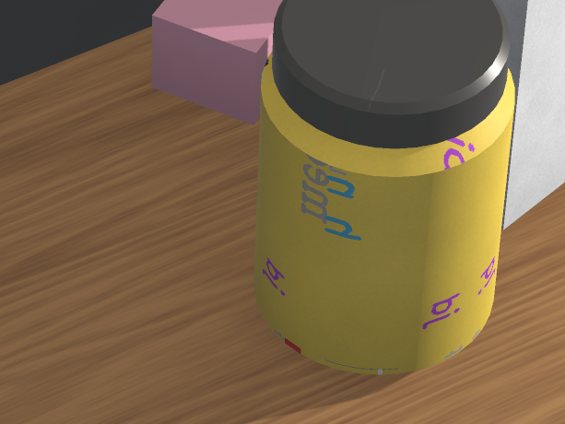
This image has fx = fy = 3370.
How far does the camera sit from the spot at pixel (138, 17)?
1.496 m
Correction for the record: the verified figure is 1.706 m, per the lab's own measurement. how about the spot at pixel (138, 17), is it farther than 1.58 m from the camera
yes
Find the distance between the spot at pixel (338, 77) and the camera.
0.909 m
